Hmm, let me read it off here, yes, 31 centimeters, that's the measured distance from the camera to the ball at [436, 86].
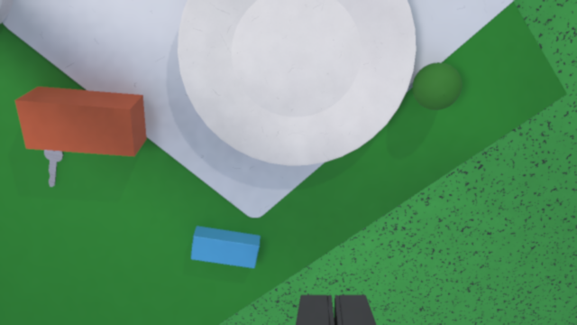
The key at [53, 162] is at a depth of 37.7 centimeters.
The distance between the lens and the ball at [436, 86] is 31 centimeters.
